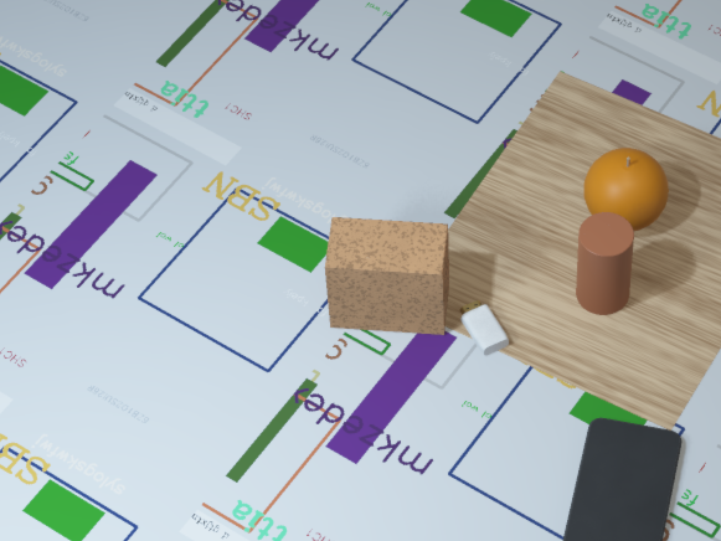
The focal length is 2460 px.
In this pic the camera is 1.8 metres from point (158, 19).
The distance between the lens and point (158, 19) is 1.8 metres.
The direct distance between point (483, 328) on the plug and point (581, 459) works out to 0.1 metres.
